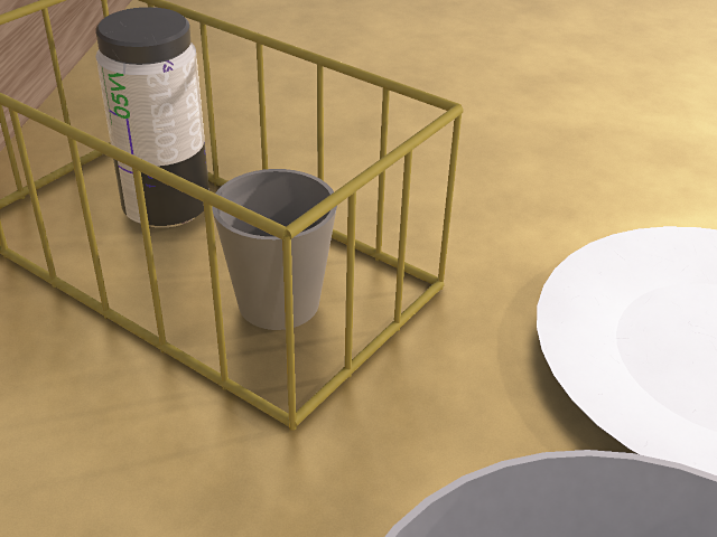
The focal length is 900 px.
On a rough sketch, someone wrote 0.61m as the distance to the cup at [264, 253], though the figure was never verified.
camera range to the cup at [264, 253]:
0.52m
